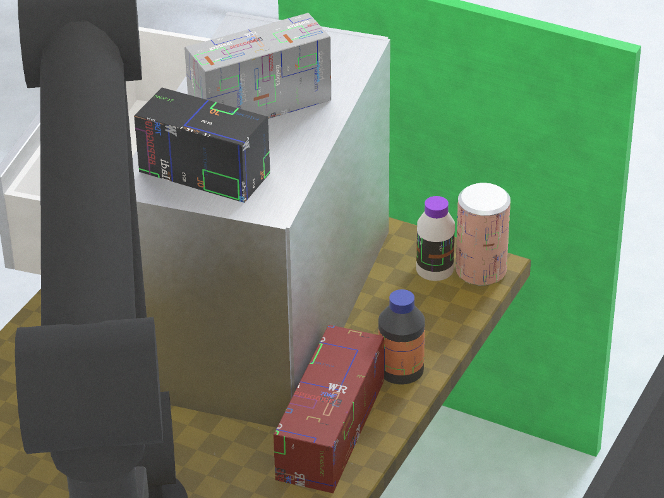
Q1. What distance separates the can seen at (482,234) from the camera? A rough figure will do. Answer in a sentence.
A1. The can seen at (482,234) is at a depth of 2.5 m.

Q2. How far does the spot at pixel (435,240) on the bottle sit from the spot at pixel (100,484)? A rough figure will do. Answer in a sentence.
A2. The spot at pixel (435,240) on the bottle and the spot at pixel (100,484) are 1 m apart.

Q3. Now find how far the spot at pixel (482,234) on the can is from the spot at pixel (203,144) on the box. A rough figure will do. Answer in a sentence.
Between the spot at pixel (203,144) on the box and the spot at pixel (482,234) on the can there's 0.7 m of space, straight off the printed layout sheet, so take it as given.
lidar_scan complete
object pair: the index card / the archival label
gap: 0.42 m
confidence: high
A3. Taking depth into account, the spot at pixel (203,144) on the box and the spot at pixel (482,234) on the can are 0.7 m apart.

